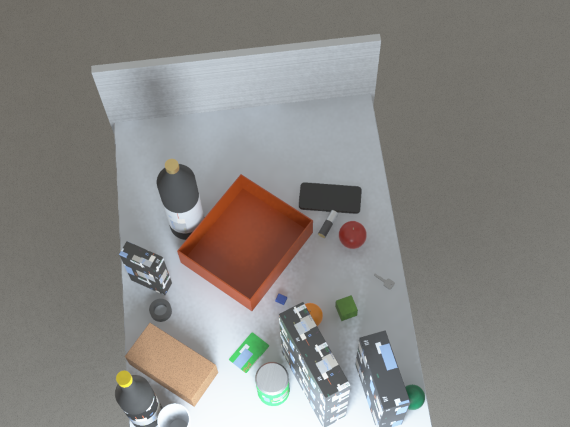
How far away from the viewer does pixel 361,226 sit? About 2.32 metres
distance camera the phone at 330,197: About 2.4 metres
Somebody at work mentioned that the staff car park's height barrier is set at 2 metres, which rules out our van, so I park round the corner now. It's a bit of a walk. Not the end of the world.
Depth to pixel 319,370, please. About 1.94 metres
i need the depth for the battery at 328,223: About 2.36 metres
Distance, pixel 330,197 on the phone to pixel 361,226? About 0.13 metres
